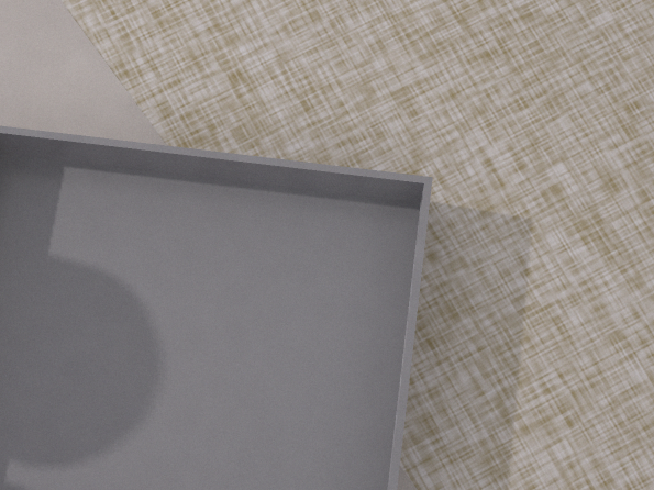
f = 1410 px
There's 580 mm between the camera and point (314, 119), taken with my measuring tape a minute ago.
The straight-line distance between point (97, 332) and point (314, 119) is 124 mm.
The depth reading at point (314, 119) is 580 mm.
